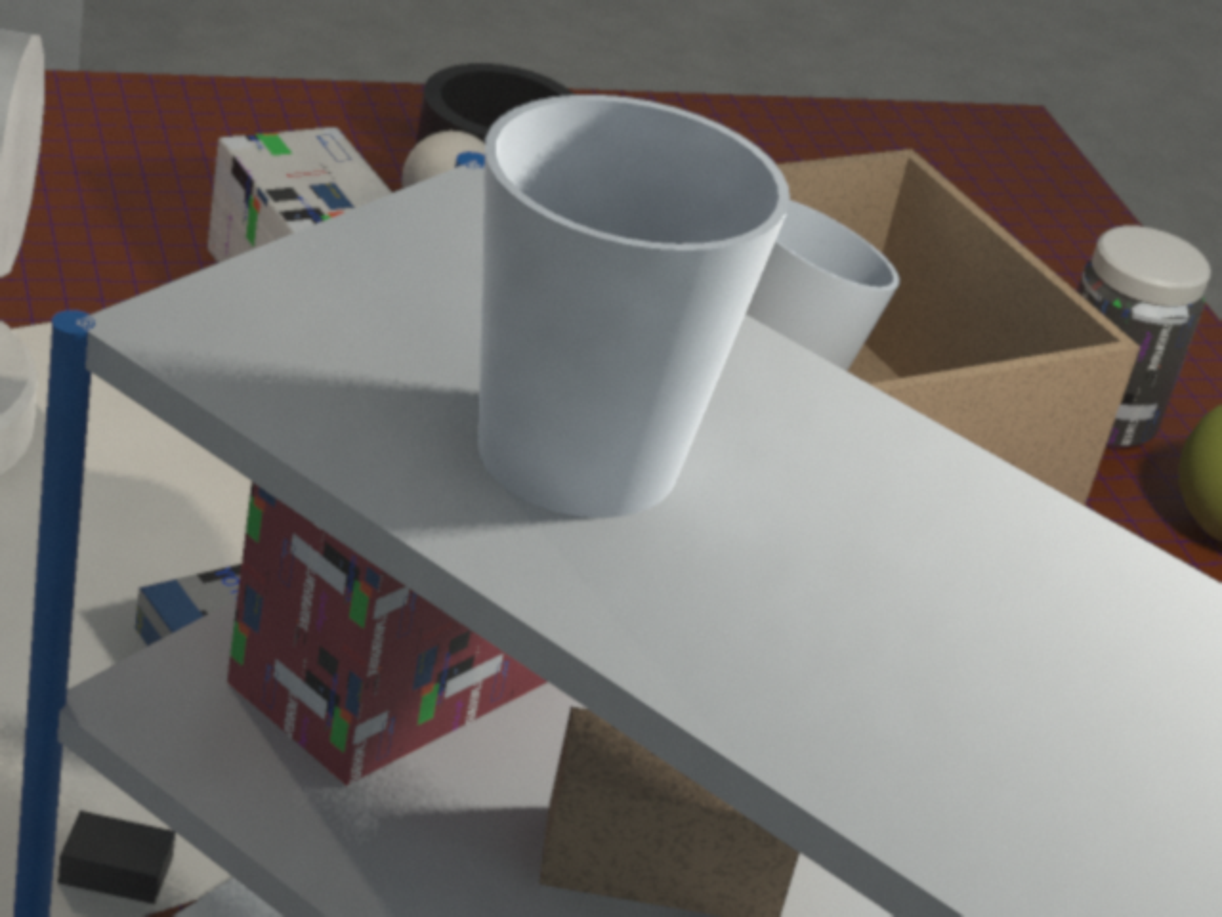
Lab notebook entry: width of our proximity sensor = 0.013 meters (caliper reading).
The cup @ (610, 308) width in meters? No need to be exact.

0.07 meters

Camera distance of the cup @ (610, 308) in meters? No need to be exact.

0.67 meters

